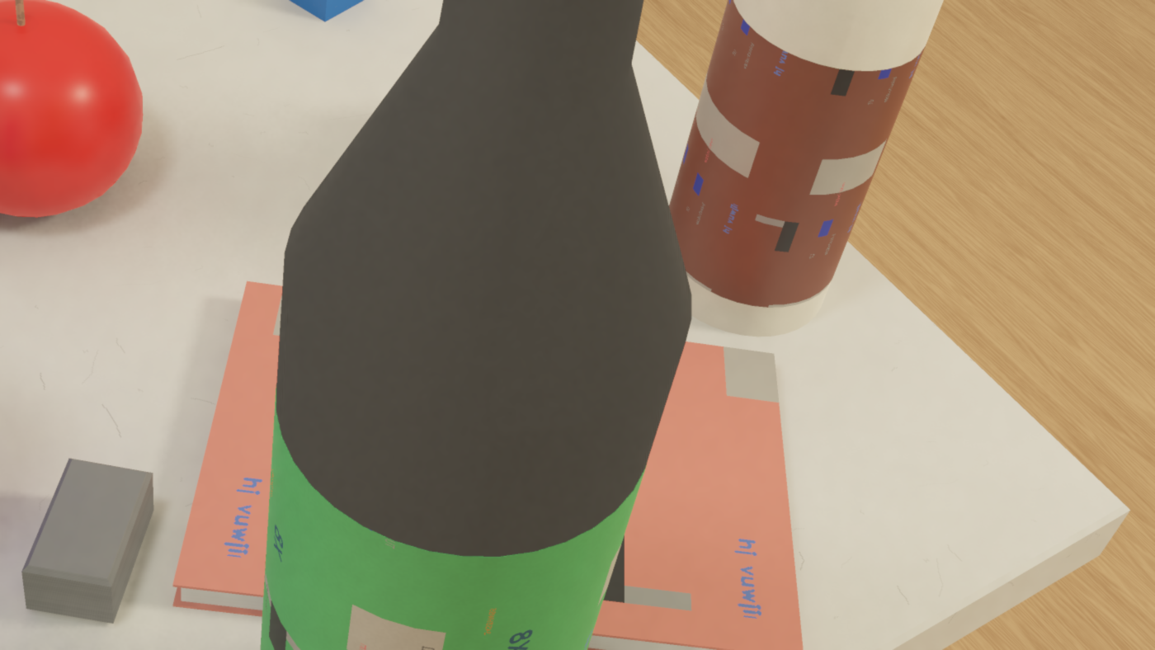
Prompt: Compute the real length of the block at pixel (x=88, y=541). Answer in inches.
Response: 1.7 in.

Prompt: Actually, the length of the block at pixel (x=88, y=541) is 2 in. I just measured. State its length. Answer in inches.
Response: 2 in.

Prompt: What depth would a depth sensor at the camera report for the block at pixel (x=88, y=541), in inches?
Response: 19.8 in.

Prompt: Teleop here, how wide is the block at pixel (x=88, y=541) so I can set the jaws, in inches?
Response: 1.2 in.

